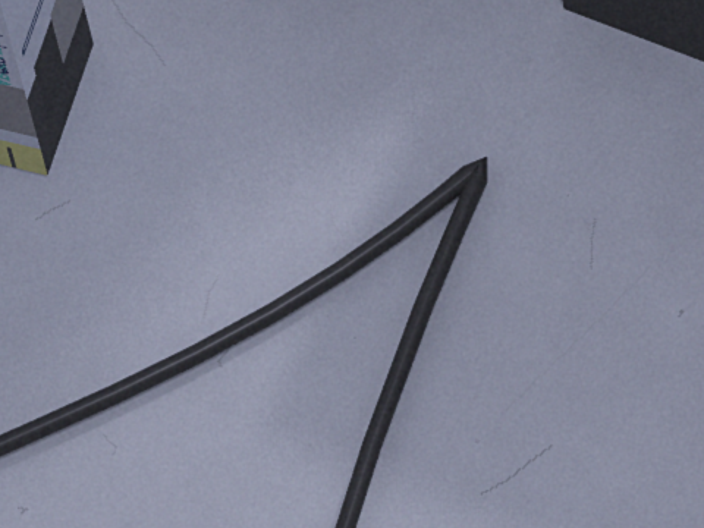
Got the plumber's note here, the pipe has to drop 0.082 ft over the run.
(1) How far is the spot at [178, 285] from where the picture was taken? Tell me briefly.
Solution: That's 6.3 ft.
